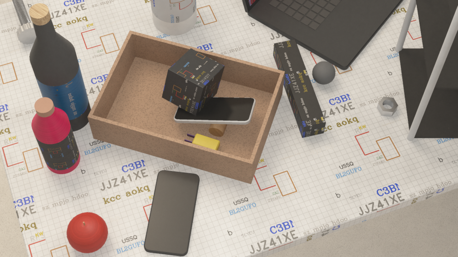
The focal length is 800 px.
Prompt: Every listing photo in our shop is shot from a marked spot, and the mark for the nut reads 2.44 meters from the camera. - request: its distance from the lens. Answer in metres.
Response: 2.44 meters

